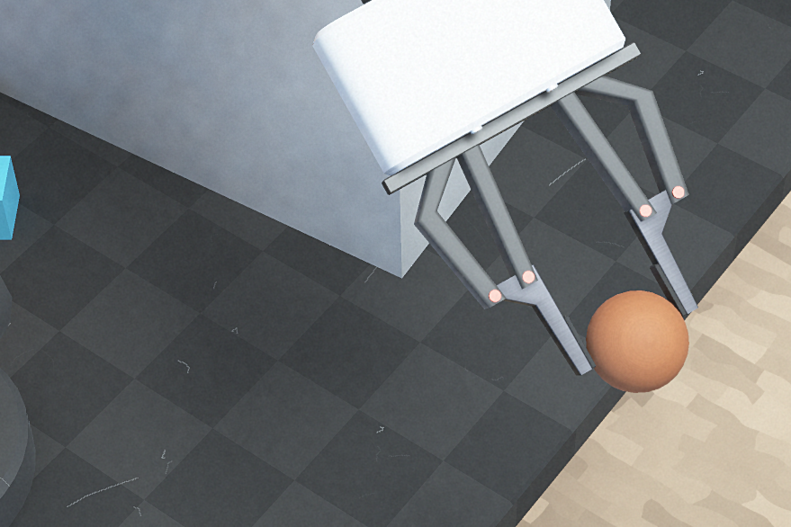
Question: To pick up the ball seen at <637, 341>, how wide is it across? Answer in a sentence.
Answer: I'd put it at 38 millimeters.

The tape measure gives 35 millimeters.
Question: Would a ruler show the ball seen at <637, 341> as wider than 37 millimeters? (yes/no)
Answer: no

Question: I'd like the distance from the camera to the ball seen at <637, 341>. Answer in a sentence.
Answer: It's 715 millimeters away.

